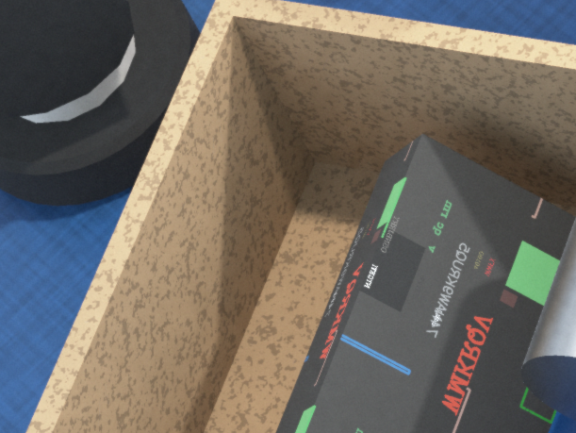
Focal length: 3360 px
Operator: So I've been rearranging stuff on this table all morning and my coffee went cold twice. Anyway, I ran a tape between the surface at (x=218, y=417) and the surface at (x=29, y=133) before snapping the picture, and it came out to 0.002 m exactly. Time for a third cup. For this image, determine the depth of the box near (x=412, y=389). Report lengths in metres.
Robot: ~1.33 m
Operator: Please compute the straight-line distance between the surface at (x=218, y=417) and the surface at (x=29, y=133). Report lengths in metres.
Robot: 0.002 m can't be right. It looks like about 0.17 m.
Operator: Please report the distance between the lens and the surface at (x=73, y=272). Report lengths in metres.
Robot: ~1.51 m
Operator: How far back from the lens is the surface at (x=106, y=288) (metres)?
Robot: ~1.35 m
